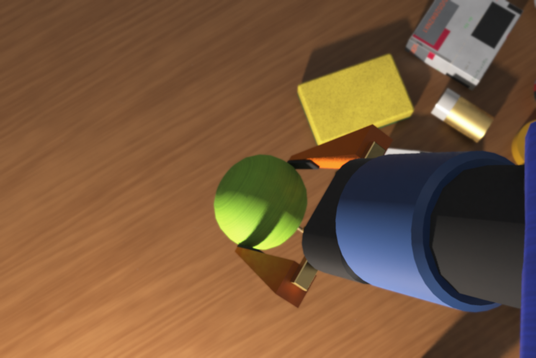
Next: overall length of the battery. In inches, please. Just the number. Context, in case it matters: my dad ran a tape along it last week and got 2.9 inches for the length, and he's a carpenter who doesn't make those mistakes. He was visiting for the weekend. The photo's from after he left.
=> 2.9
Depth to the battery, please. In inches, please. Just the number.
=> 38.3
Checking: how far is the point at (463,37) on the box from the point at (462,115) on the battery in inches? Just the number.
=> 4.4
